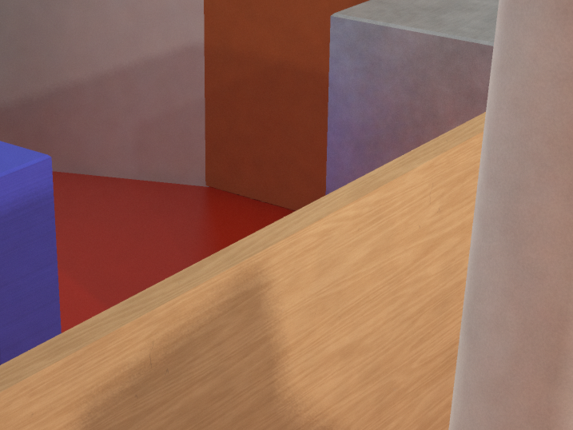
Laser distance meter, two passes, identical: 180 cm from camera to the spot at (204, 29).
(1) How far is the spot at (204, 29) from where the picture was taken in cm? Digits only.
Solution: 180
